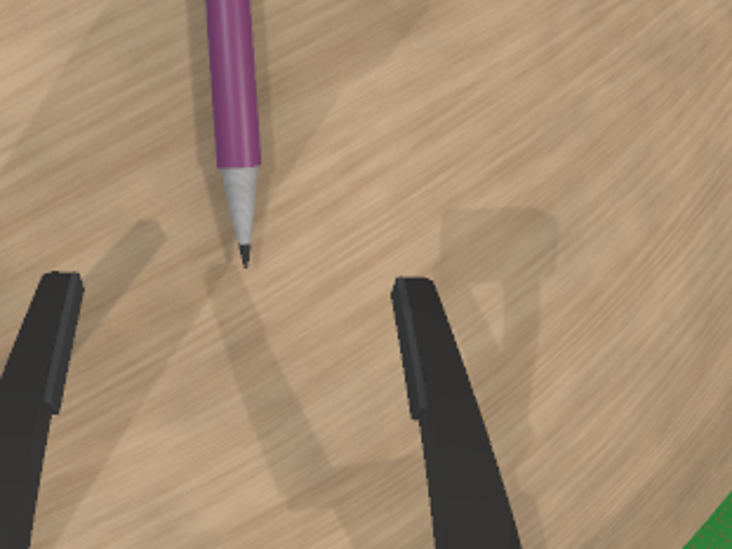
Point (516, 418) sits 26 centimeters from the camera.
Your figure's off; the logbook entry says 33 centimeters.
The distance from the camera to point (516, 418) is 33 centimeters.
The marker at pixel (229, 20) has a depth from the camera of 19 centimeters.
